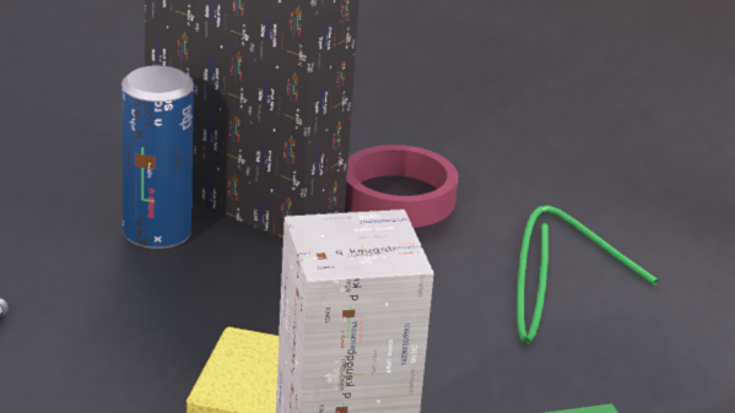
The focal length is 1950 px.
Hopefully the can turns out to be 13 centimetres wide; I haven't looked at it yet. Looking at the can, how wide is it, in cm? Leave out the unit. 5.1
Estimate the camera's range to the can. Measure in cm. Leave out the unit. 144.4
